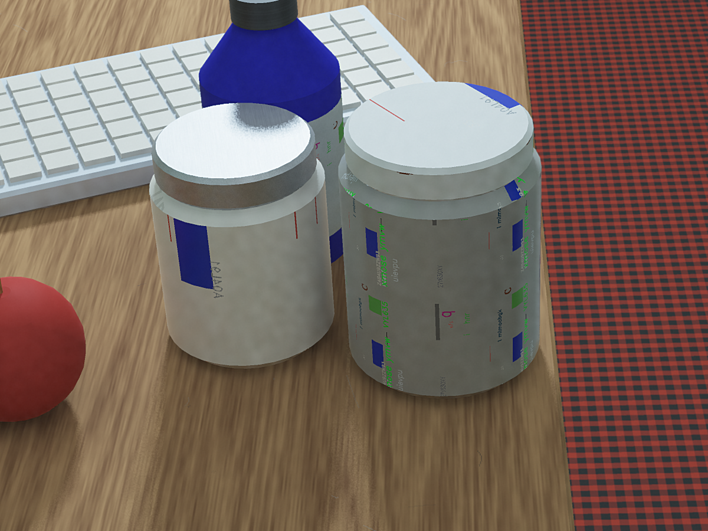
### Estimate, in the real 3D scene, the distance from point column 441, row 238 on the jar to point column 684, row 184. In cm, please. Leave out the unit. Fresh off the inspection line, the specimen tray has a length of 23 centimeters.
172.4

